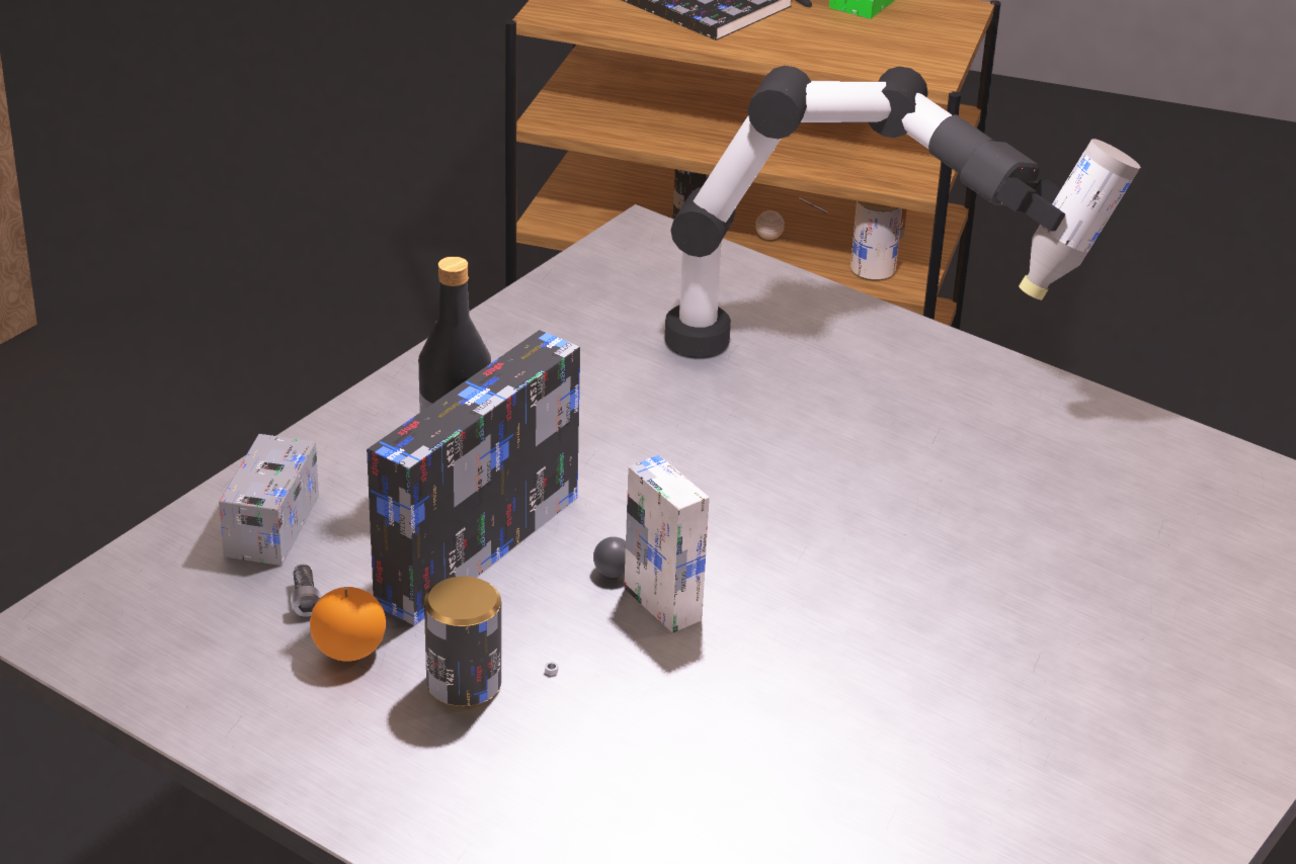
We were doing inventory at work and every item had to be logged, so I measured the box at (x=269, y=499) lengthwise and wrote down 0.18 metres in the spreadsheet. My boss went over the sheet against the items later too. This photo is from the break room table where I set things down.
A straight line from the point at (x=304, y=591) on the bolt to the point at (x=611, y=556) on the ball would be 0.39 metres long.
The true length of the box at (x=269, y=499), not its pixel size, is 0.18 metres.
